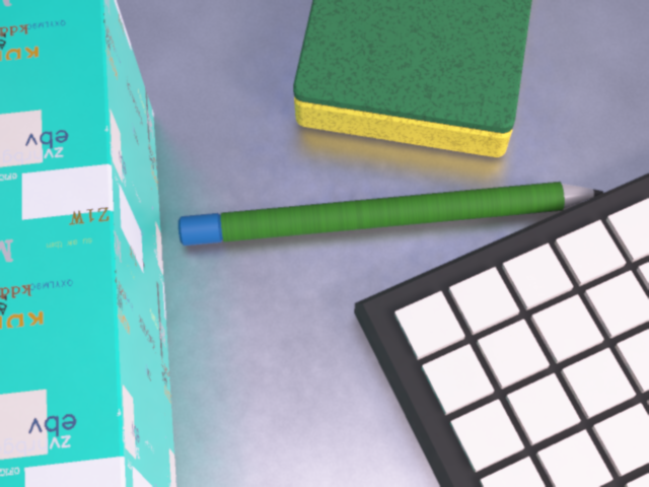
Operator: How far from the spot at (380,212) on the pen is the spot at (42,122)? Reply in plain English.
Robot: Approximately 0.121 metres.
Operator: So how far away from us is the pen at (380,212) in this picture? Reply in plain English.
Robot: Close to 0.361 metres.
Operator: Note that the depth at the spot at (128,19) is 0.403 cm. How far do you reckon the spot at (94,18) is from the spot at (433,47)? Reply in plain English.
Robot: Roughly 0.122 metres in a straight line.
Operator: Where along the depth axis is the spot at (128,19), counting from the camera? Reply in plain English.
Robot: 0.403 cm can't be right. It looks like about 0.403 metres.
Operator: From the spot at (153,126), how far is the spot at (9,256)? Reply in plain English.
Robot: It comes to 0.122 metres.
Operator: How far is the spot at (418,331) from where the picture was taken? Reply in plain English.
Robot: Maybe 0.338 metres.
